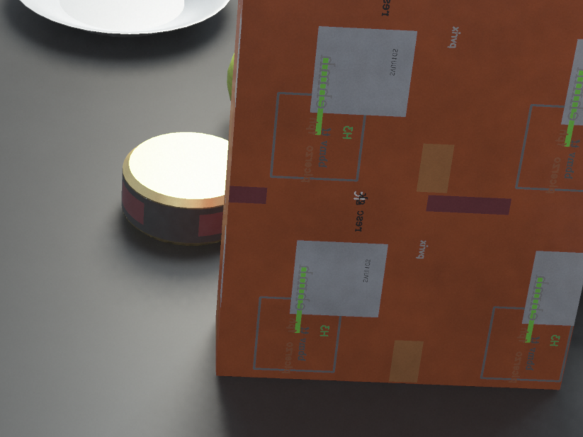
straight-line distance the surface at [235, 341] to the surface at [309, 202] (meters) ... 0.1
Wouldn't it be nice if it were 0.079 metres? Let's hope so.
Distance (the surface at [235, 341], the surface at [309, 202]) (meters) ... 0.1
